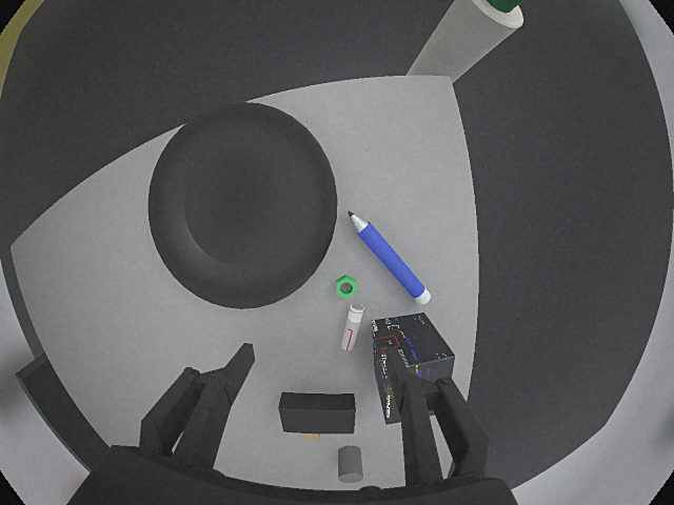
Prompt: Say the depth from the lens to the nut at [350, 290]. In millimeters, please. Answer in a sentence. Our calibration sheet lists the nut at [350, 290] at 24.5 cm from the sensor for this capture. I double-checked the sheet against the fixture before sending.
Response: Measured from the camera, the nut at [350, 290] is 245 mm away.

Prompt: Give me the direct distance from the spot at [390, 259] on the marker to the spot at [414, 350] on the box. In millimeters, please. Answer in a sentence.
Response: A string stretched from the spot at [390, 259] on the marker to the spot at [414, 350] on the box would measure 86 mm.

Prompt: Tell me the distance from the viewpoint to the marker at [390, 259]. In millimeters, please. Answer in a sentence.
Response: Seen from the camera, the marker at [390, 259] lies at a depth of 227 mm.

